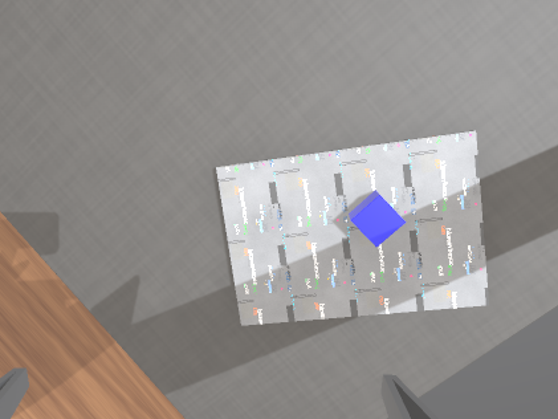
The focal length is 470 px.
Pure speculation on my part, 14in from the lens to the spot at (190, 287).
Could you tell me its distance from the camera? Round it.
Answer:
about 17in
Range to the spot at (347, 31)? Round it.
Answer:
about 15in
